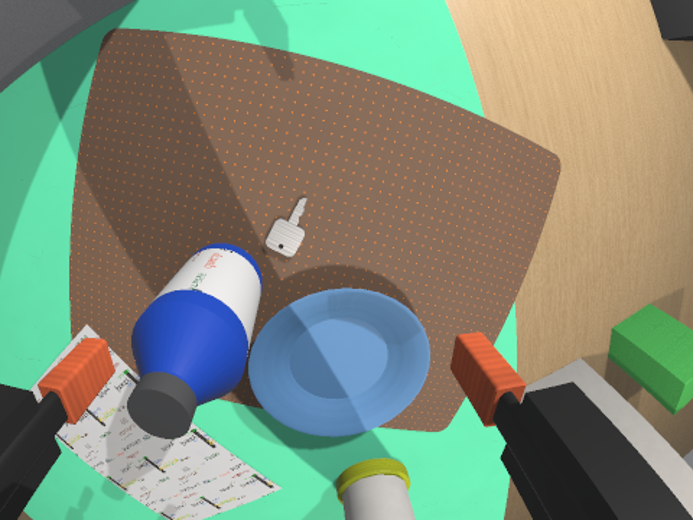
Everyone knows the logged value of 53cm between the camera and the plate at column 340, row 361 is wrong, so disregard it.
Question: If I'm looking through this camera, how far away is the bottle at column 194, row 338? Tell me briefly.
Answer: Around 15.4cm.

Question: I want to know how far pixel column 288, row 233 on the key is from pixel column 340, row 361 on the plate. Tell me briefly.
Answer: Approximately 12.7cm.

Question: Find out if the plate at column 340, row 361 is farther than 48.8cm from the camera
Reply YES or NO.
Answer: NO

